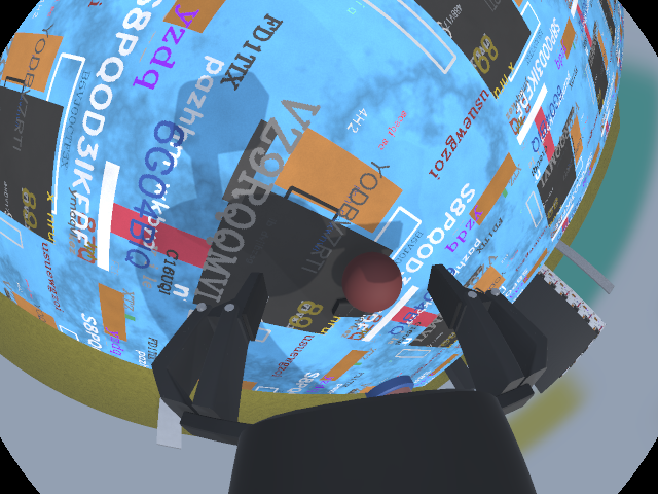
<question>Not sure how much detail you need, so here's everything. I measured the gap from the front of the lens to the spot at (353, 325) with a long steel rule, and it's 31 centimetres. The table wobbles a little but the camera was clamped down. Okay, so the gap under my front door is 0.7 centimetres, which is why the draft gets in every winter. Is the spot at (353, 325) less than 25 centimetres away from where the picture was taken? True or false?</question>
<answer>false</answer>
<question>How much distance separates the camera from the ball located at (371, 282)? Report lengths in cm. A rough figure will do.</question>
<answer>20 centimetres</answer>
